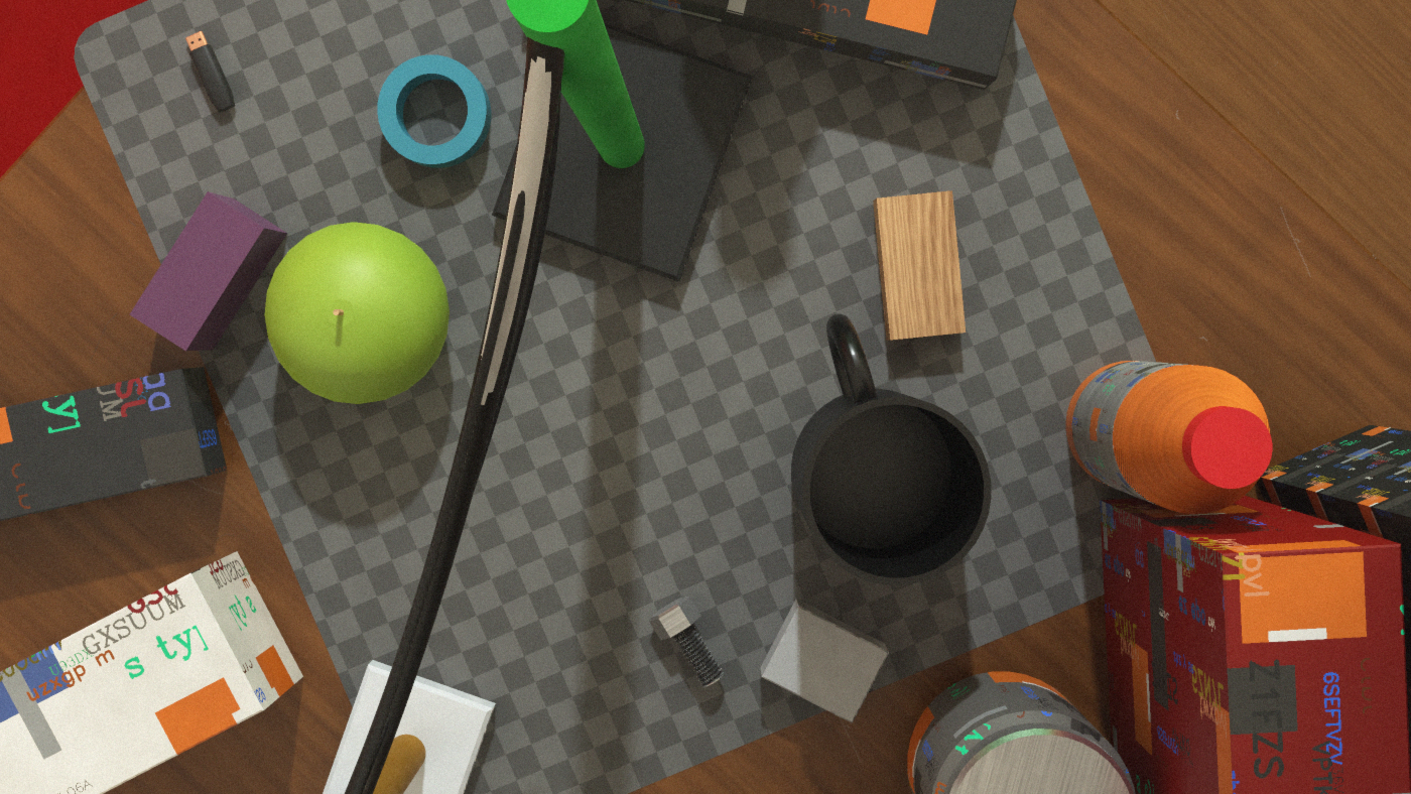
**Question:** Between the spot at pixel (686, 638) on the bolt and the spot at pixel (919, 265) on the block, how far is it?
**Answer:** 198 millimetres

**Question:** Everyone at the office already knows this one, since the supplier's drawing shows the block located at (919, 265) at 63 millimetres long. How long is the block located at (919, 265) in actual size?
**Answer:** 63 millimetres

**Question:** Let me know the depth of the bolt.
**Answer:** 825 millimetres

